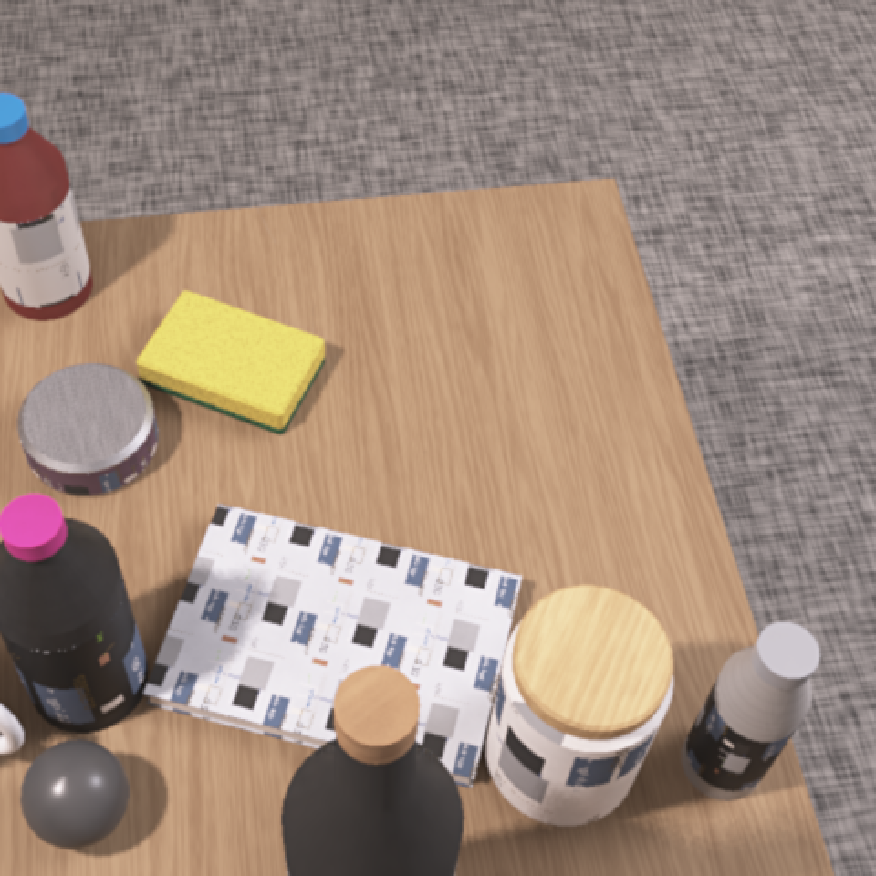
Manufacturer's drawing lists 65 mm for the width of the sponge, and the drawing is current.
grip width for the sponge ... 65 mm
